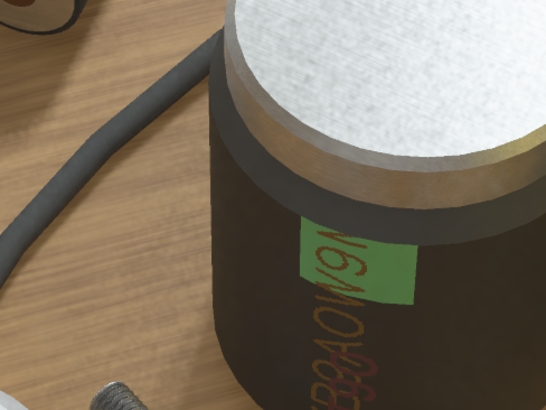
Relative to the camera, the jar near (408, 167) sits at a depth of 51 cm.
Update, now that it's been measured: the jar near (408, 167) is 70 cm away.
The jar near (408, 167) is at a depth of 70 cm.
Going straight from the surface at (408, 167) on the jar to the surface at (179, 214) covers 18 cm.
